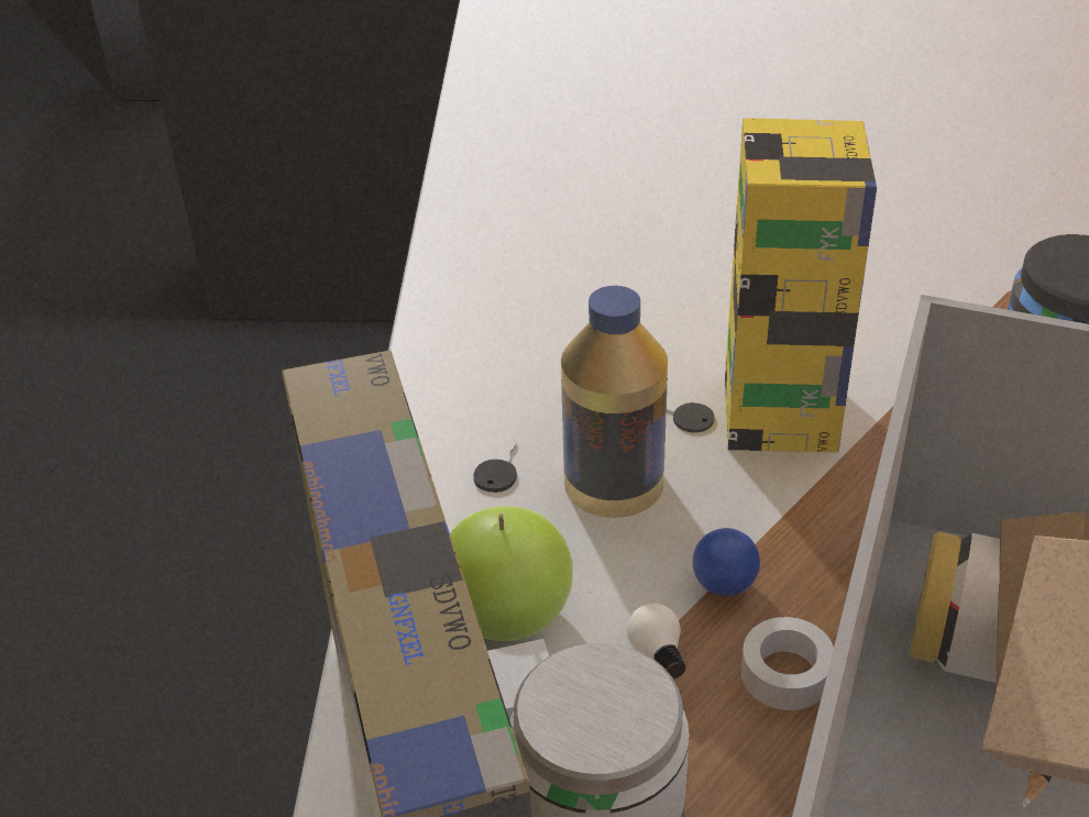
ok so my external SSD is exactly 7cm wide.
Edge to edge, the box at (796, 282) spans 7.8cm.
